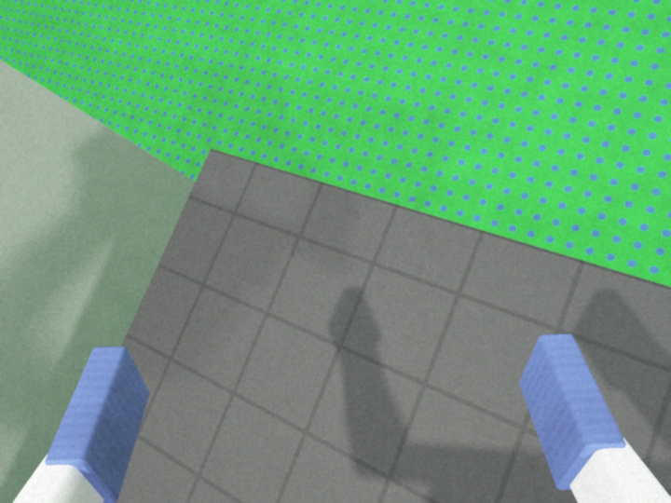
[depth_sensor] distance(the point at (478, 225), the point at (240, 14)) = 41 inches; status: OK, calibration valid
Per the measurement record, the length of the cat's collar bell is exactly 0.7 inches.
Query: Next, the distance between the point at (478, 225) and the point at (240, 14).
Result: No need to estimate: it's 41 inches.
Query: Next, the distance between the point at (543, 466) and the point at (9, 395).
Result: I get 17.9 inches.
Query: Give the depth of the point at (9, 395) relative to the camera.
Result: The depth is 17.2 inches.
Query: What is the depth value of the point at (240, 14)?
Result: 60.6 inches from the camera.
